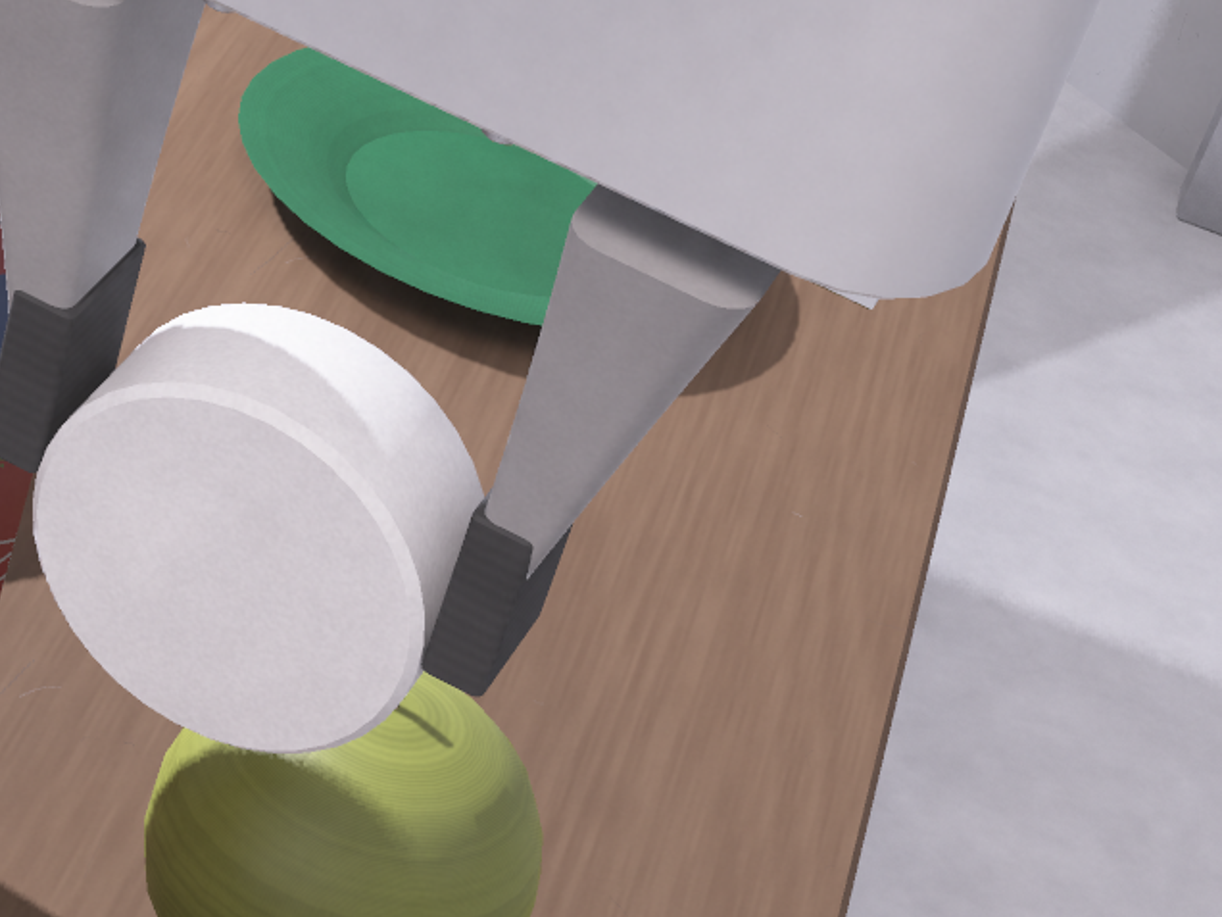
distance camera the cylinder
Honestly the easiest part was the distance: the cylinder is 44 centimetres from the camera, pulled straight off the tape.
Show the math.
Distance ≈ 44.0 cm (your figure)
No estimate is needed, so the answer is 44.0 cm.
